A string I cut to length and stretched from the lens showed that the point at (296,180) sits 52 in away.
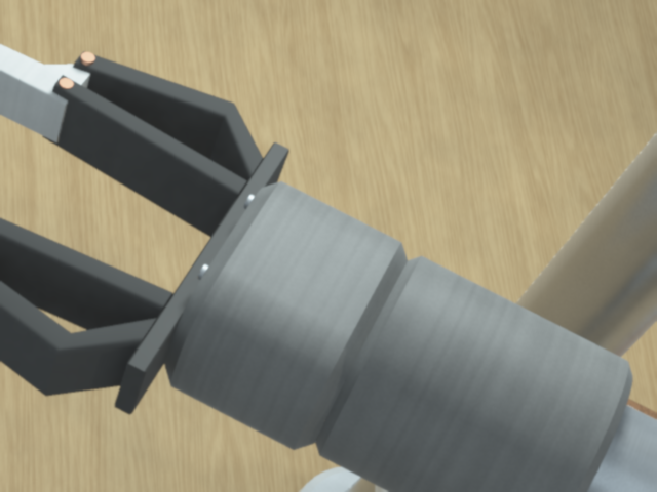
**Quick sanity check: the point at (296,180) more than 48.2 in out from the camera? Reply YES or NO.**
YES

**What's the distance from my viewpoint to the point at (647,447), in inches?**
25.7 in

